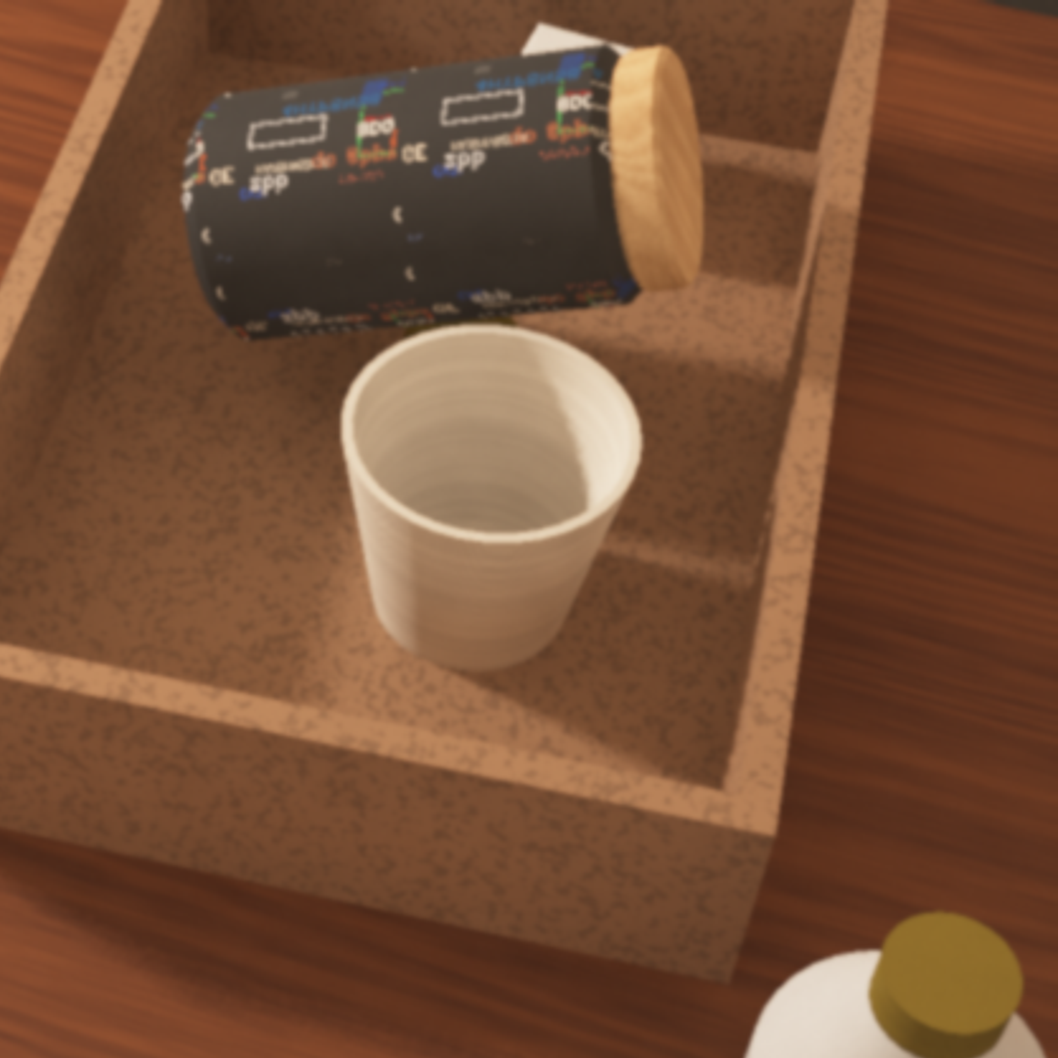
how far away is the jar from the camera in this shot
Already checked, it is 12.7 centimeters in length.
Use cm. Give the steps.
True size ≈ 12.7 cm (your figure)
Endpoints: (185, 217), (697, 166)
Size in the image = √((697 - 185)² + (217 - 166)²) = 515 px
Focal length ≈ 2480 px
Depth = focal length · true size / size in the image = 2480 · 12.7 / 515 = 61.2 cm
